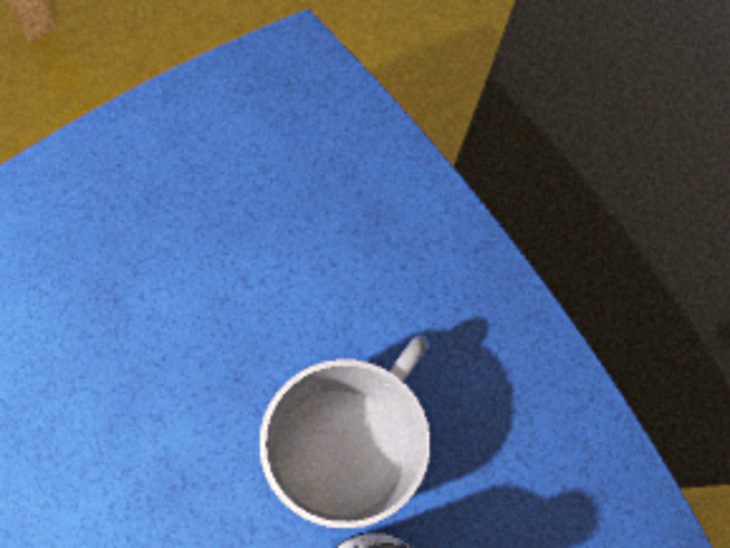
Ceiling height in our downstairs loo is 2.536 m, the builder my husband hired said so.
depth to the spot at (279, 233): 0.394 m
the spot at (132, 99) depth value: 0.433 m
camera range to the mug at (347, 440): 0.339 m
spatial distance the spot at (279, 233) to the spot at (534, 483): 0.248 m
